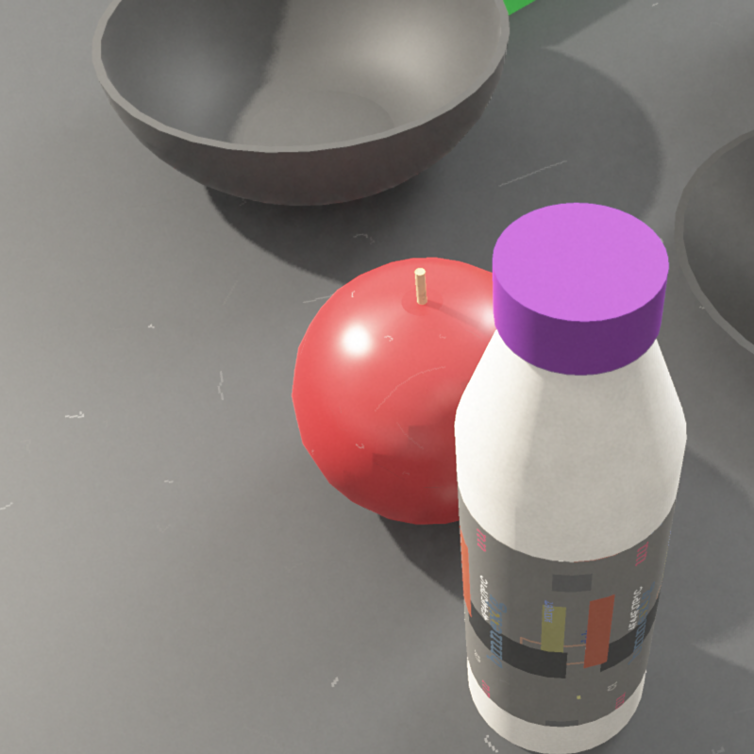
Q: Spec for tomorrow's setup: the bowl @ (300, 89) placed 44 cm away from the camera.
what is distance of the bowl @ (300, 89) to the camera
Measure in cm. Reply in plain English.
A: The depth is 47.4 cm.
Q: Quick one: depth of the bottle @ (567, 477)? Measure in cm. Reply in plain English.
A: Approximately 21.7 cm.
